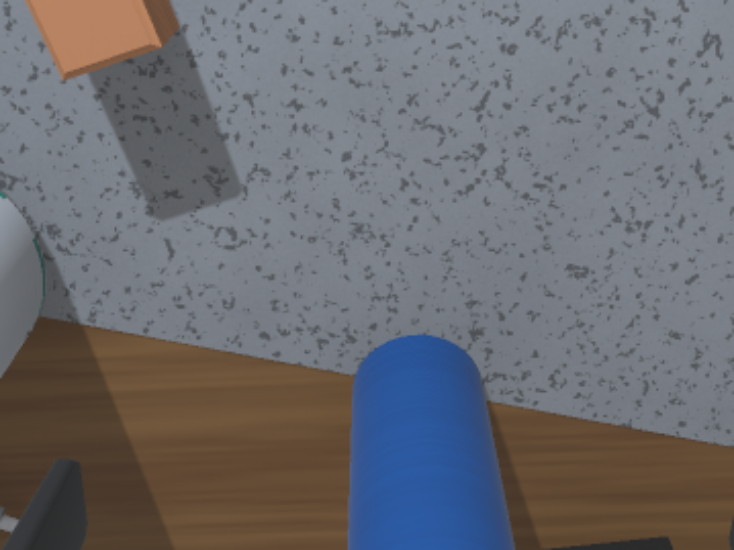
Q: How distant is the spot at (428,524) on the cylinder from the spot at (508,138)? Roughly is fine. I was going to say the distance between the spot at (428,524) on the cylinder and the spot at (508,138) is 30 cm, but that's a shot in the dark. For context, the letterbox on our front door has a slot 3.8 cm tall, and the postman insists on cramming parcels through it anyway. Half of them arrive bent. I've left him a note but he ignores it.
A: 9 cm
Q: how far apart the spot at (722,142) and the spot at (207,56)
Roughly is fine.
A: 11 cm
